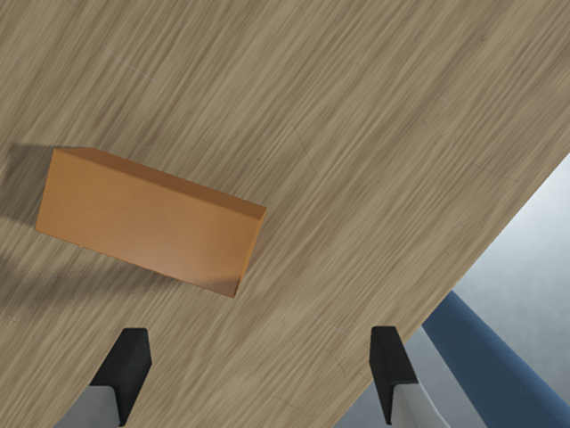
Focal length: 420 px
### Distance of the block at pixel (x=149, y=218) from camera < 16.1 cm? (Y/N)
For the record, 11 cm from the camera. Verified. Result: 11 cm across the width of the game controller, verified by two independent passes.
Y

